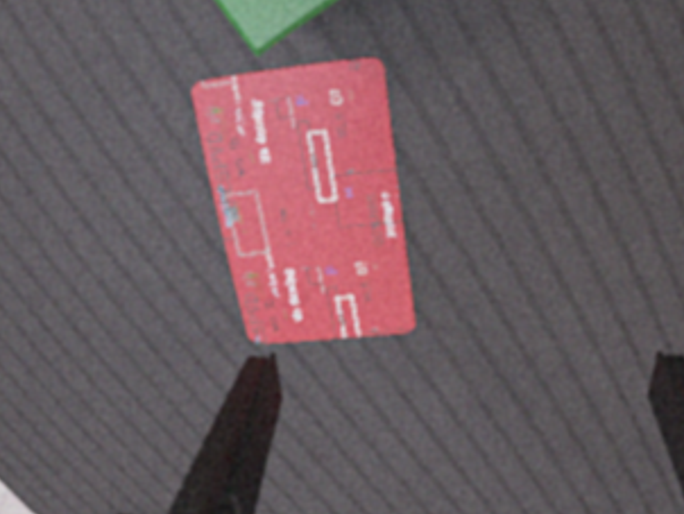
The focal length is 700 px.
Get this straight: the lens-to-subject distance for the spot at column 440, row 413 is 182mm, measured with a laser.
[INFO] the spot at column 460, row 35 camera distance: 139mm
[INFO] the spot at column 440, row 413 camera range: 182mm
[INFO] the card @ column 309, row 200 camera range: 159mm
